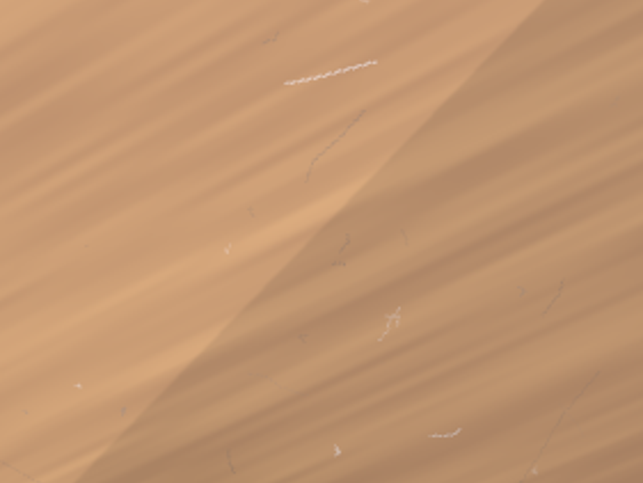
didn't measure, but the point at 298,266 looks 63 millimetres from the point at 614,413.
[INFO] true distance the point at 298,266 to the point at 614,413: 70 millimetres
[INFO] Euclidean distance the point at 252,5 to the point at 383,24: 21 millimetres
